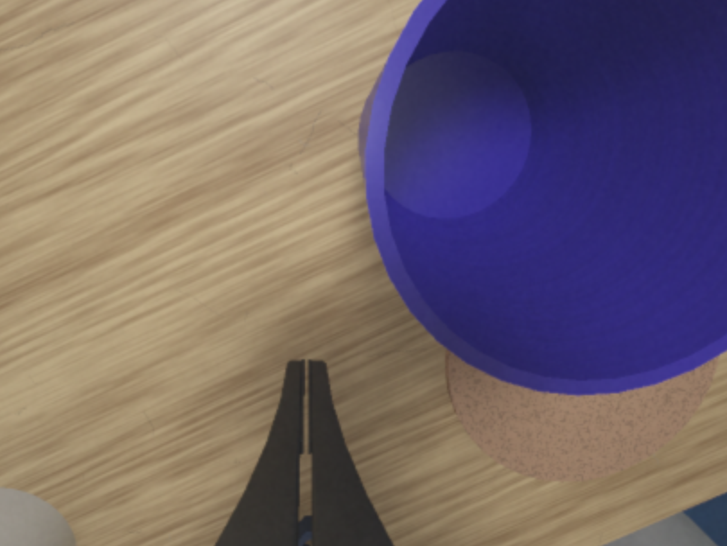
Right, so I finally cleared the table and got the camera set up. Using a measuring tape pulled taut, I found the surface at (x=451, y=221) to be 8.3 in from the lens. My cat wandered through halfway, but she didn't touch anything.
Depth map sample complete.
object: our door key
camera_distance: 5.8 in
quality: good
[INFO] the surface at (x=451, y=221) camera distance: 8.3 in
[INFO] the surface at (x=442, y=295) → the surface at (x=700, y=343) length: 2.2 in
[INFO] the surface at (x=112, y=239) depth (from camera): 7.8 in
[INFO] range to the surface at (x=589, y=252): 6.5 in
